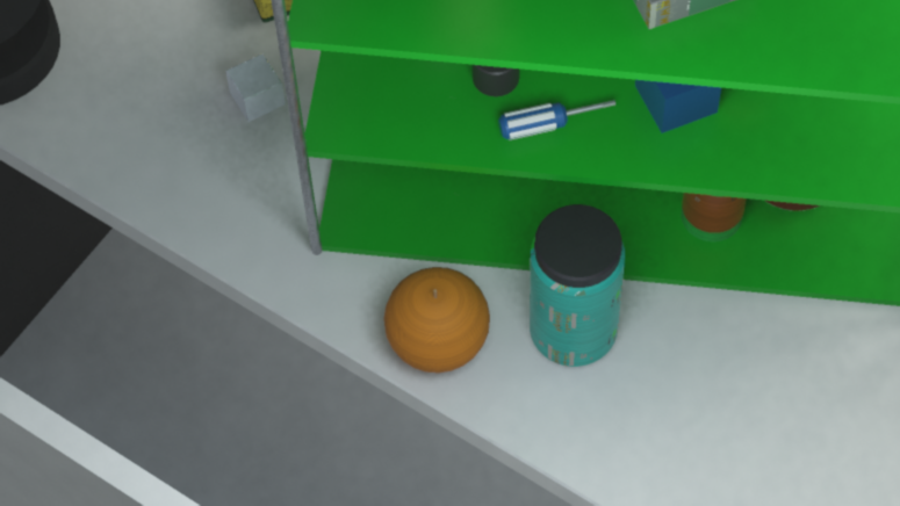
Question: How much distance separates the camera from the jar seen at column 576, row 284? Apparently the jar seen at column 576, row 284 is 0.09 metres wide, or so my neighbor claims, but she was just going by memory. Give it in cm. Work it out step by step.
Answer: Actual size ≈ 6.9 cm
Endpoints: (529, 283), (621, 287)
Size in pixels = sqrt((621 - 529)^2 + (287 - 283)^2) = 92 px
Focal length ≈ 2140 px
Depth = focal length * actual size / size in pixels = 2140 * 6.9 / 92 = 160.5 cm
